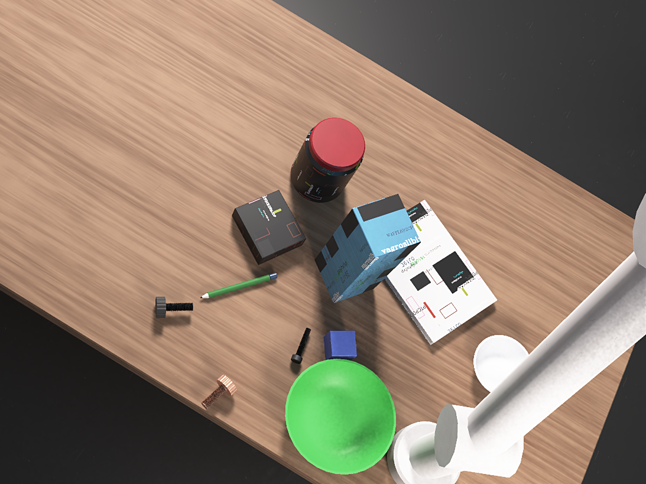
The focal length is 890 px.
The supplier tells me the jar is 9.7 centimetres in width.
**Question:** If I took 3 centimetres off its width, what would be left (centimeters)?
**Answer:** 6.7 centimetres

